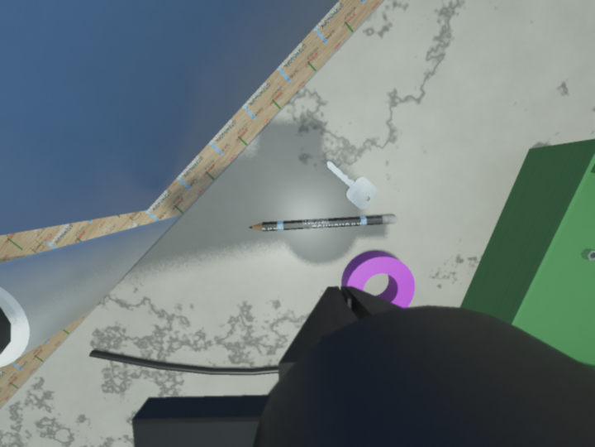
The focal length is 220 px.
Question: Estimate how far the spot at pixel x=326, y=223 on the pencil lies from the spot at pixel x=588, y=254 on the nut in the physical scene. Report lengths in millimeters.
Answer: 261 mm

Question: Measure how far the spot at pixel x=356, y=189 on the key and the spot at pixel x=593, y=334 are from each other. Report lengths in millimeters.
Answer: 308 mm

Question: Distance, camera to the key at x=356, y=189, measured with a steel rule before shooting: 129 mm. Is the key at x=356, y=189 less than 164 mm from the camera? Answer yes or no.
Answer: Yes

